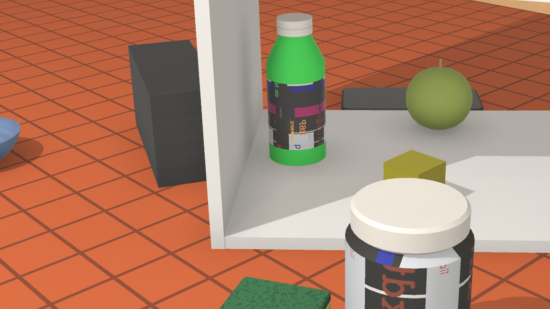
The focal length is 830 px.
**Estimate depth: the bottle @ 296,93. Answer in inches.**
27.1

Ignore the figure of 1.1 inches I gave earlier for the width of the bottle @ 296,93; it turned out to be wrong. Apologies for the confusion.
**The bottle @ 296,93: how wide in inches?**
1.9

